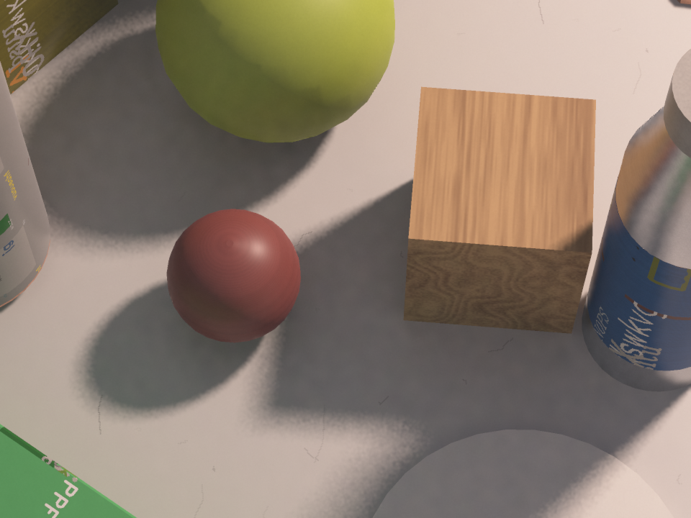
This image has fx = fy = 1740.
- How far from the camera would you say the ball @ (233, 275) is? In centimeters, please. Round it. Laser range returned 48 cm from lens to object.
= 48
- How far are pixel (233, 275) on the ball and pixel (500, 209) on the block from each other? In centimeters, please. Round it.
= 8
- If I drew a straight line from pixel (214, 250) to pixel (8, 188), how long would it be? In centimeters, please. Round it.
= 6
